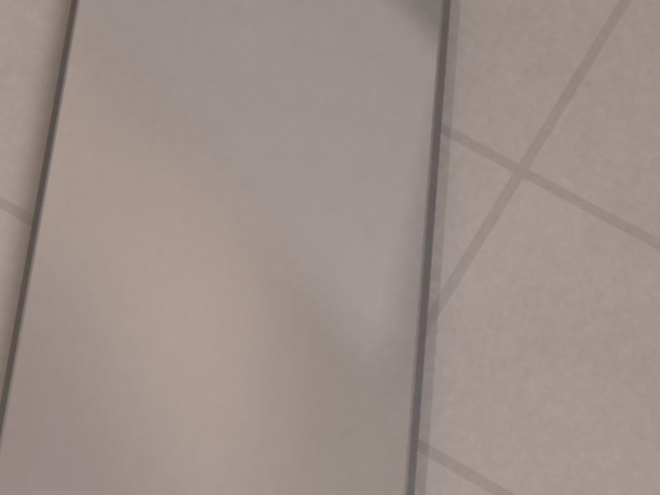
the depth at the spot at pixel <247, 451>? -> I'd estimate 0.289m.
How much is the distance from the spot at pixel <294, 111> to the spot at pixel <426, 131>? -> Just about 0.026m.
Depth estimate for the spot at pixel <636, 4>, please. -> The spot at pixel <636, 4> sits about 0.336m away.
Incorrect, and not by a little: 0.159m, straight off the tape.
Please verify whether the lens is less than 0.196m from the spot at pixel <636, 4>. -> Yes
